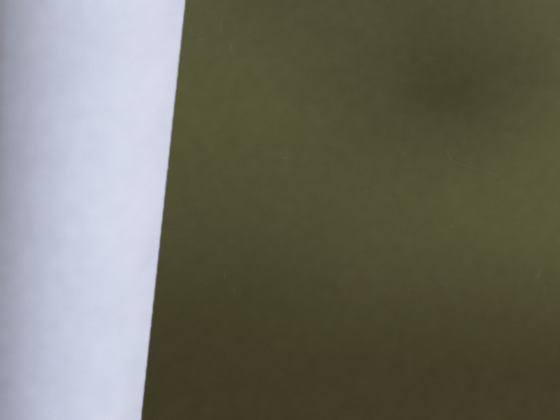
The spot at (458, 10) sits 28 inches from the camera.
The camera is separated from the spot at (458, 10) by 28 inches.
